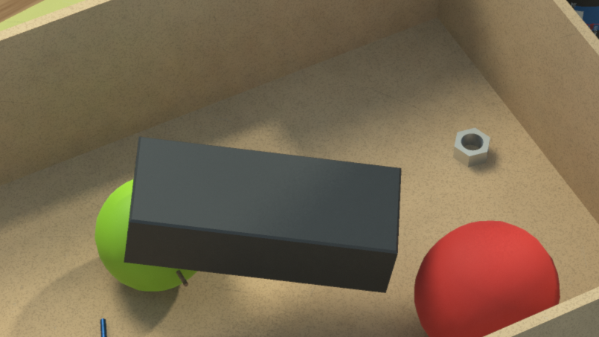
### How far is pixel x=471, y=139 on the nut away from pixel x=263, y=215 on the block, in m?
0.2 meters

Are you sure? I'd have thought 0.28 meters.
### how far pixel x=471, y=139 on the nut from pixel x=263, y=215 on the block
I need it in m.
0.2 meters

